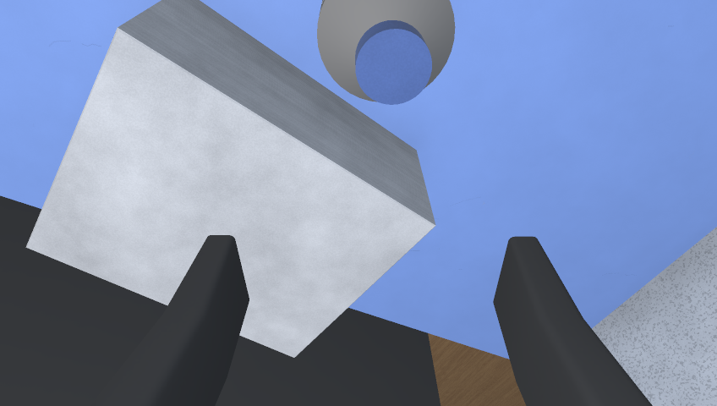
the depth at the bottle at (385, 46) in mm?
approx. 168 mm
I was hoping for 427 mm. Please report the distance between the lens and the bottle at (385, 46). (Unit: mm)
approx. 168 mm
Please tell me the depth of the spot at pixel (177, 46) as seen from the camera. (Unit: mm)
approx. 229 mm
